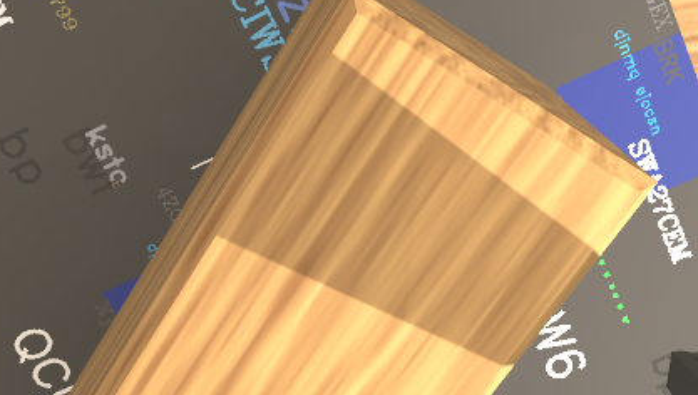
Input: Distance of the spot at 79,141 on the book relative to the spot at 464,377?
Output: 6.7 cm
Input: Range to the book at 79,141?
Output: 12.8 cm
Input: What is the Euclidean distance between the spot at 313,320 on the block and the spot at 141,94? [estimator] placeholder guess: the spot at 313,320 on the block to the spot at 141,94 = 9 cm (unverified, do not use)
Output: 5.4 cm
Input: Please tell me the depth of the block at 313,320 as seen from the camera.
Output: 8.5 cm
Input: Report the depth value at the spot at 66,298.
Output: 13.5 cm
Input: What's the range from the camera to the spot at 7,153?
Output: 12.9 cm
